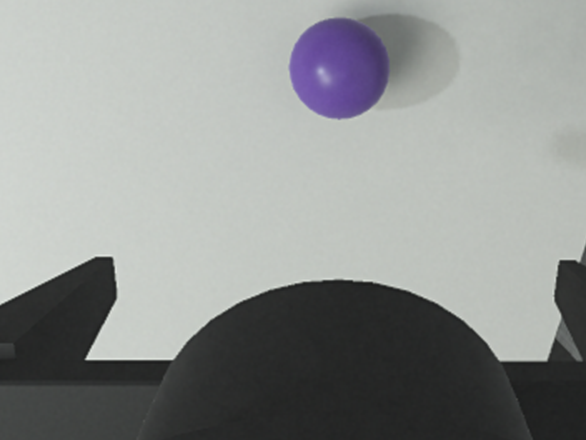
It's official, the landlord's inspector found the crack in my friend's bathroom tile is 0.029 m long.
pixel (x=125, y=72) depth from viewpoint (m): 0.266
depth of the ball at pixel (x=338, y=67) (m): 0.23
